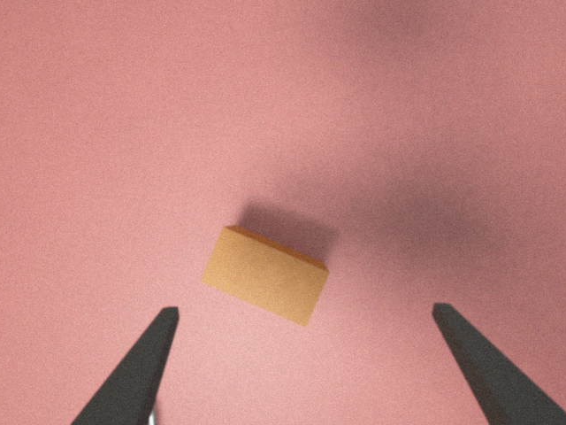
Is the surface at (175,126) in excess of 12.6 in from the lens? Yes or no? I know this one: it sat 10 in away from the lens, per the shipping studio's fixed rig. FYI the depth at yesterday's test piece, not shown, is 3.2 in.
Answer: No
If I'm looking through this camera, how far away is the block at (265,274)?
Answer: 8.1 in
